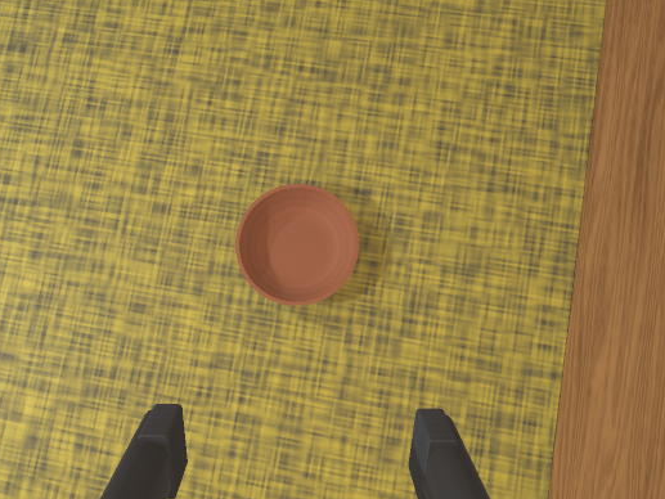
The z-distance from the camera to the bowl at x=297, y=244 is 34 centimetres.
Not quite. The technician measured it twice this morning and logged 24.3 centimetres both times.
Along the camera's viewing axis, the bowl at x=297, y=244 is 24.3 centimetres out.
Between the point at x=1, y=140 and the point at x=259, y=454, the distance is 24.6 centimetres.
